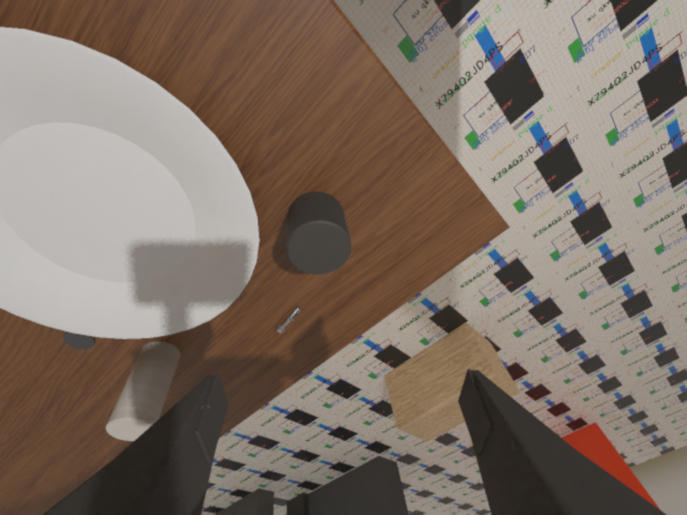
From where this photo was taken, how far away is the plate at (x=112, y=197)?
~7.8 in
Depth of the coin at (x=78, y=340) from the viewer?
~10.4 in
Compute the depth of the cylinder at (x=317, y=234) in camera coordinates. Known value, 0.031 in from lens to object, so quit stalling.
Roughly 7.3 in. The 0.031 in figure must have the wrong number or unit.
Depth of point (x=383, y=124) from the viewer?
~7.7 in
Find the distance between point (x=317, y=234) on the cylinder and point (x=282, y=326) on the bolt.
~4.7 in
